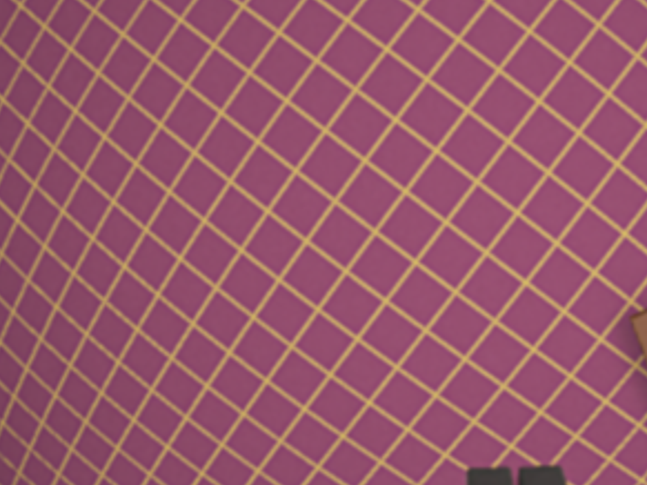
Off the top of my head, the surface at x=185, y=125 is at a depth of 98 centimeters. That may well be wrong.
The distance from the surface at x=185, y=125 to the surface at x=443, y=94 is 8.6 centimeters.
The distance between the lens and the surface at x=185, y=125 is 21.3 centimeters.
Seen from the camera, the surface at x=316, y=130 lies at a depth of 20.4 centimeters.
